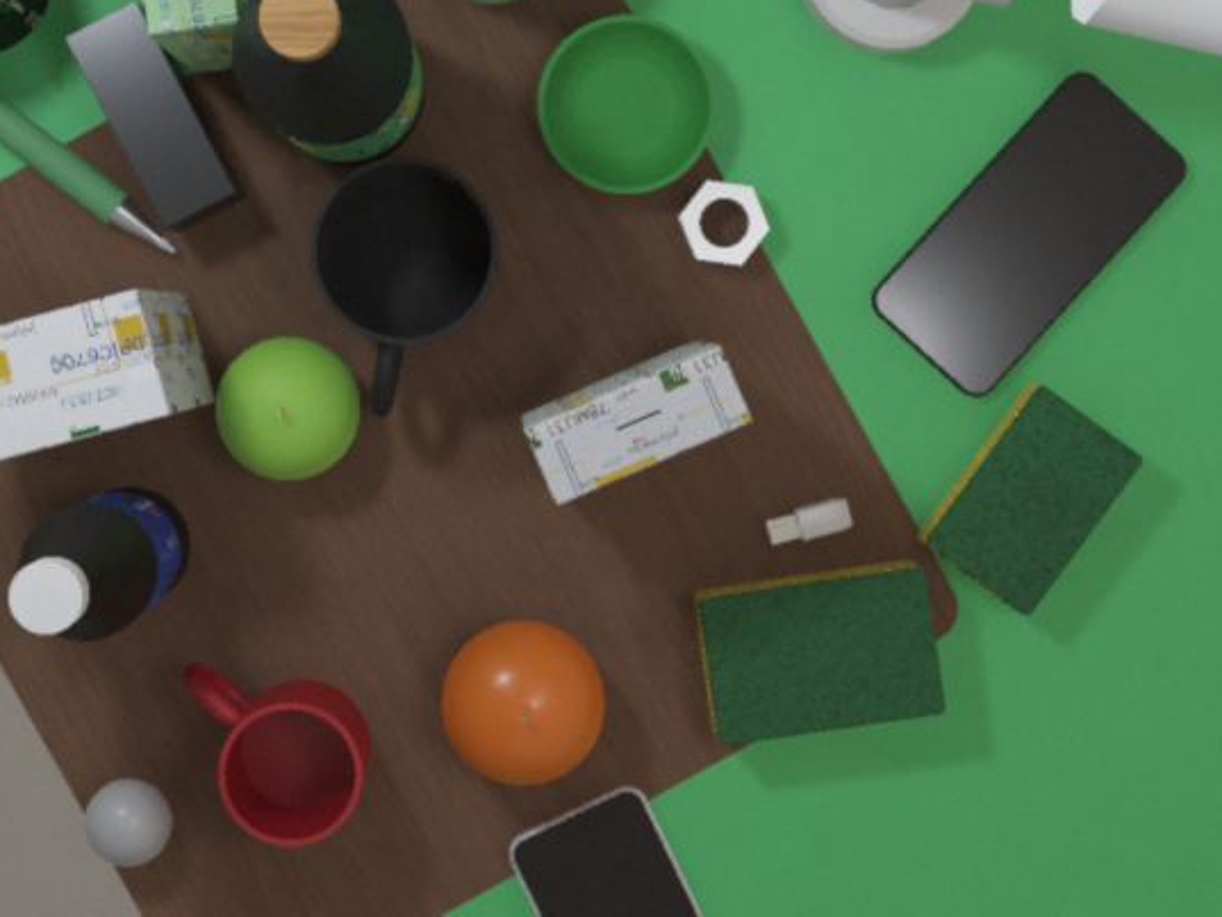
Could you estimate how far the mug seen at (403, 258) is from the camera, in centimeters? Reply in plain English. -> The range from the camera to the mug seen at (403, 258) is 124.6 centimetres.
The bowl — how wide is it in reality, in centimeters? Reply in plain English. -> Width-wise, the bowl comes in at 8.7 centimetres.
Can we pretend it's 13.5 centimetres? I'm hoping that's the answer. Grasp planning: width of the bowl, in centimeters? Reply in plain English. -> For the bowl, the width is 8.7 centimetres.
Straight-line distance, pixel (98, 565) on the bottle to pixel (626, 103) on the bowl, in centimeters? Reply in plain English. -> The segment joining pixel (98, 565) on the bottle and pixel (626, 103) on the bowl has a length of 36.3 centimetres.
